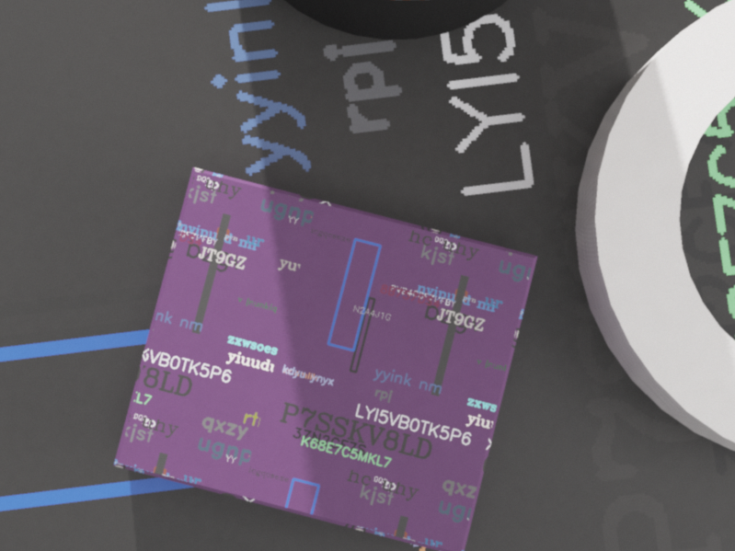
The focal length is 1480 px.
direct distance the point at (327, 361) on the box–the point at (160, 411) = 0.04 meters
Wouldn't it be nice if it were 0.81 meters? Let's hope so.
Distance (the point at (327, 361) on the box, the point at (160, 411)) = 0.04 meters
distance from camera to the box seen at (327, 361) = 0.33 meters
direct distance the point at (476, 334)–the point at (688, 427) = 0.06 meters
